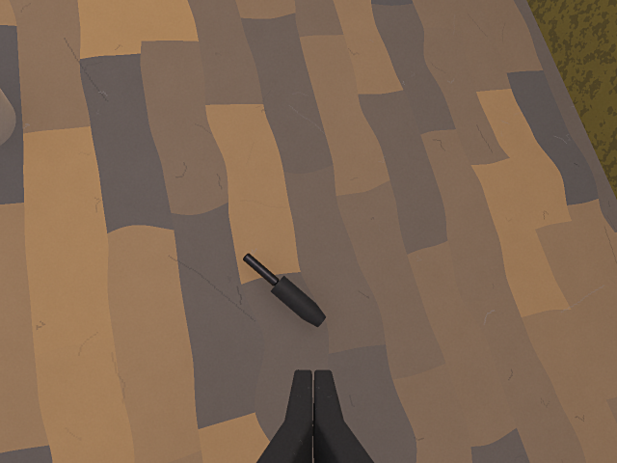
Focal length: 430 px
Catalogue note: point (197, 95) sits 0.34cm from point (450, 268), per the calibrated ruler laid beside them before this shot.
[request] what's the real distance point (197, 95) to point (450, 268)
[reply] 0.34cm can't be right. It looks like about 15cm.
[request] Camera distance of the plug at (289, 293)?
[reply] 17.8cm.
